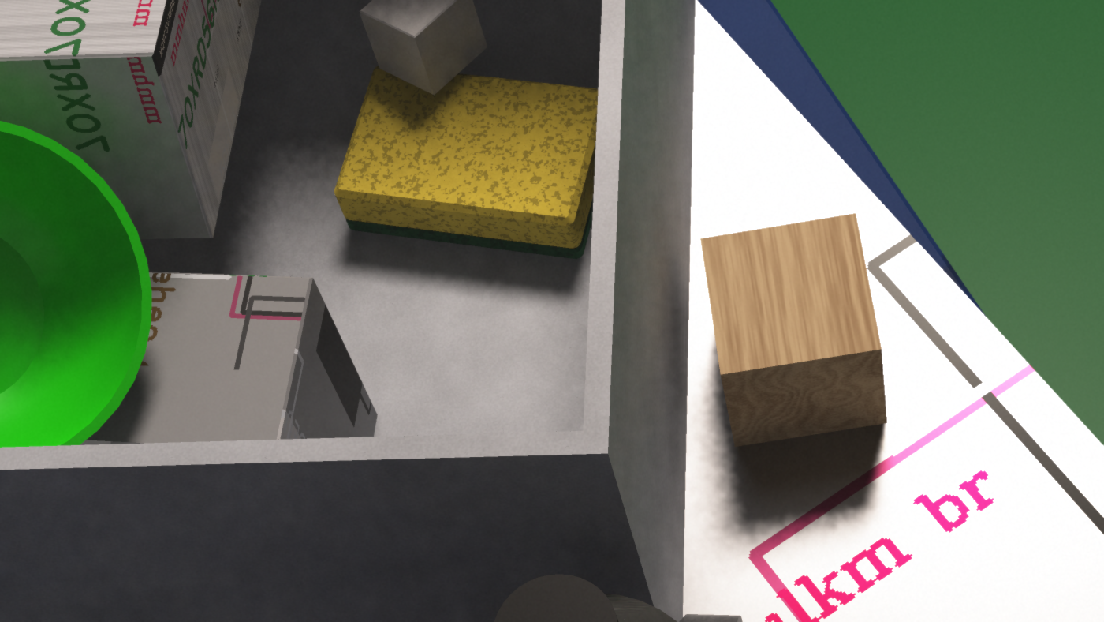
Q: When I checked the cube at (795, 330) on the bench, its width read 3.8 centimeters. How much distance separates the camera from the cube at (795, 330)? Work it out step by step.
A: Actual size = 3.8 cm (your figure)
Edges: (716, 343), (875, 317)
Size in the image = sqrt((875 - 716)**2 + (343 - 317)**2) = 161 px
Focal length ~ 2420 px
Depth = focal length * actual size / size in the image = 2420 * 3.8 / 161 = 57.1 cm
